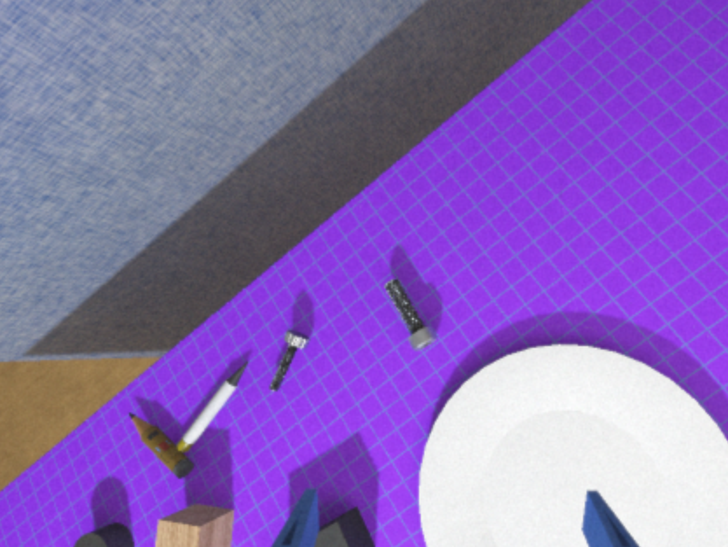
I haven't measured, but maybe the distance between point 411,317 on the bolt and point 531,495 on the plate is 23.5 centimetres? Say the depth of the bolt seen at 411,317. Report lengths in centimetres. 42.4 centimetres
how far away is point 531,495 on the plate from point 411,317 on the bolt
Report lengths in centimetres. 17.8 centimetres
